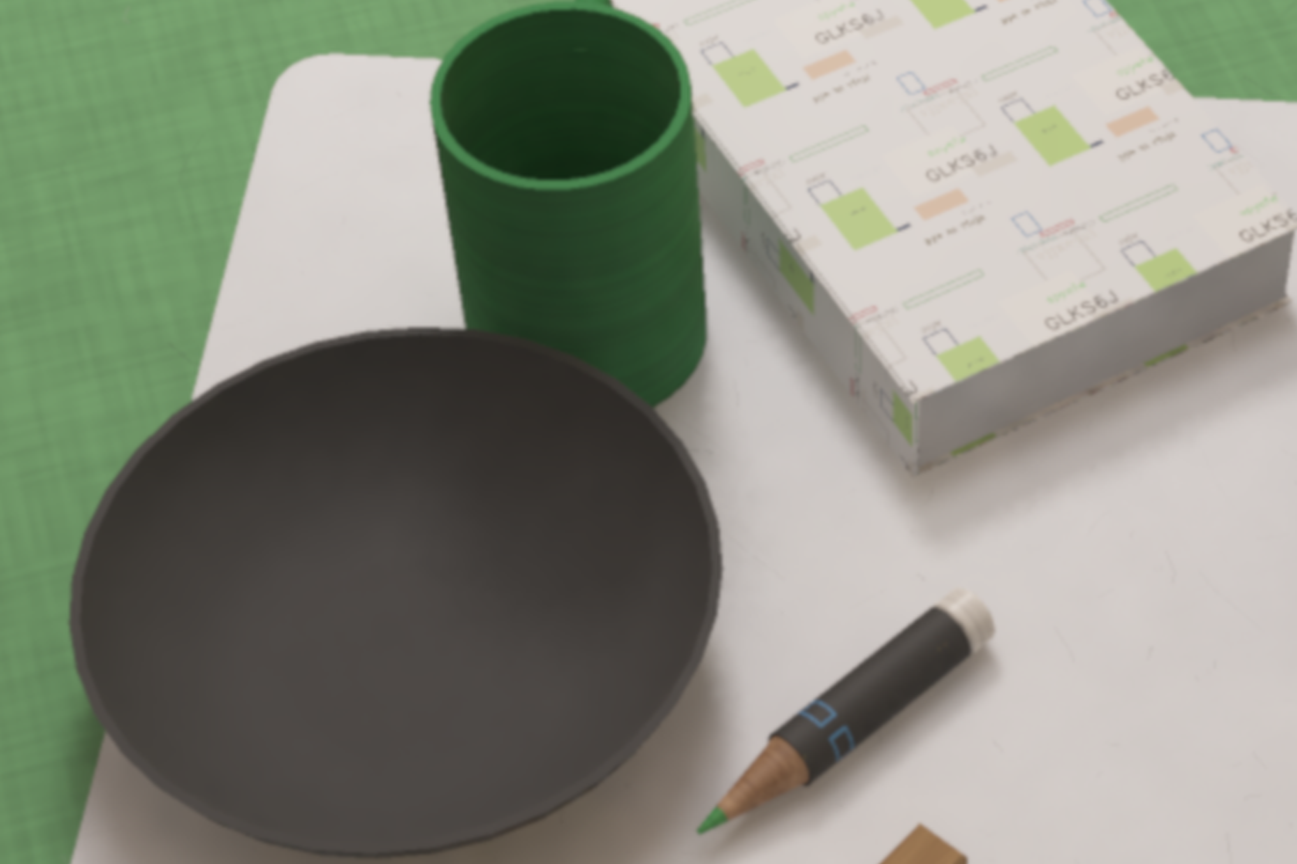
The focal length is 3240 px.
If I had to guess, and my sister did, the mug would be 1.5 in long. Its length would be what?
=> 4 in
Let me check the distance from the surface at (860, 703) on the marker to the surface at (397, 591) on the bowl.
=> 5.5 in
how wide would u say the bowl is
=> 6.9 in
